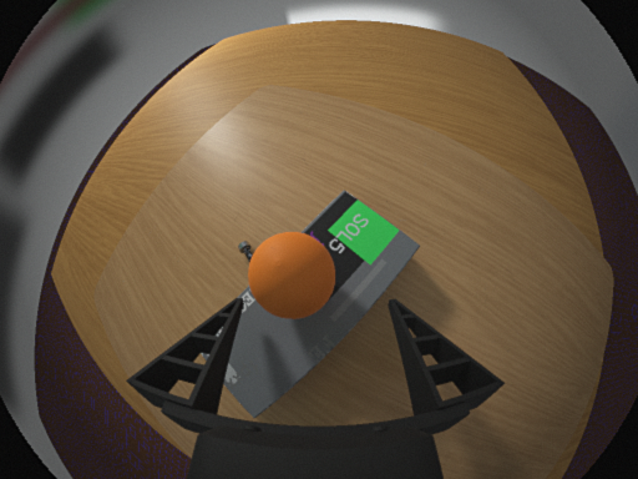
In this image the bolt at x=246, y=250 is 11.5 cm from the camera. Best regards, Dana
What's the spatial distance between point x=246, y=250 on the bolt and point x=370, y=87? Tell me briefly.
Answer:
I get 17.9 cm.
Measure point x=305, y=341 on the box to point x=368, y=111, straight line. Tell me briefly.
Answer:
16.5 cm
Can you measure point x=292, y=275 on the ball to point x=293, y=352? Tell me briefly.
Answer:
I get 4.1 cm.
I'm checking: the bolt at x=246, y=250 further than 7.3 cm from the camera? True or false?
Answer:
true
